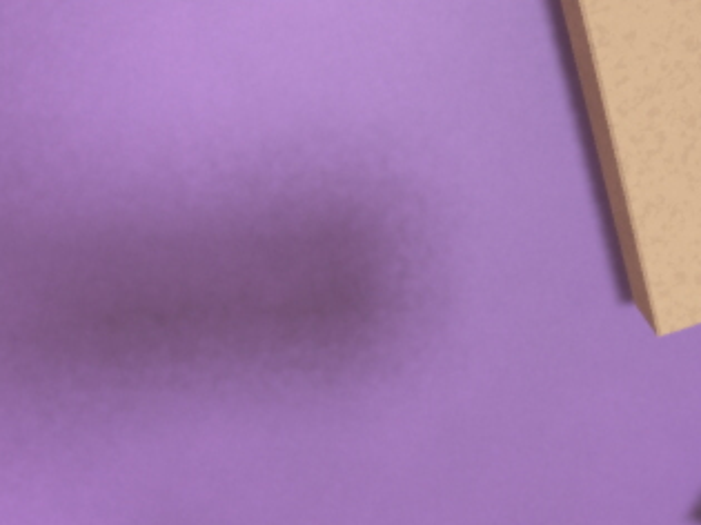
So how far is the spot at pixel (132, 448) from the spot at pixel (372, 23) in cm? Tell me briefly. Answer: roughly 12.3 cm
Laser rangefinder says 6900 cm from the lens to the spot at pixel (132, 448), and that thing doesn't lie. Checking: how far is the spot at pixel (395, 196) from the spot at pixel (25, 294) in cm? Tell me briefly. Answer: About 9.1 cm apart.
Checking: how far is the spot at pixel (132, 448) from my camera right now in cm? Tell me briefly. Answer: 6900 cm can't be right. It looks like about 25 cm.
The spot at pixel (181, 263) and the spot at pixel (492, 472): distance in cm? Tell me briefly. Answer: They're about 10 cm apart.
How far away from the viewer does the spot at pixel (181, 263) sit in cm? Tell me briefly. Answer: I'd say 23.2 cm.
